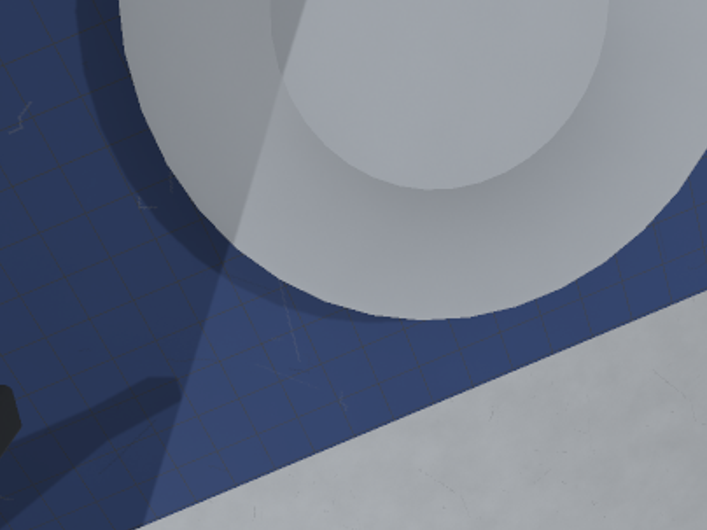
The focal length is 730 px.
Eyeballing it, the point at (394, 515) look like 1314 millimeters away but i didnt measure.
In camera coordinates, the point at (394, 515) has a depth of 1117 millimeters.
